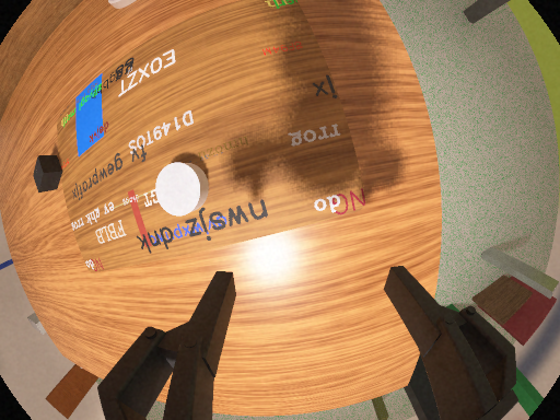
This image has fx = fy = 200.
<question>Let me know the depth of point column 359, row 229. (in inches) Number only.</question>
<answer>6.6</answer>
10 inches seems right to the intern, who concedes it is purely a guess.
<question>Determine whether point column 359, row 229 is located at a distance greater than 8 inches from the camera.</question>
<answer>No.</answer>
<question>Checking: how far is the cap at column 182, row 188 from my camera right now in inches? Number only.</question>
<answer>5.7</answer>
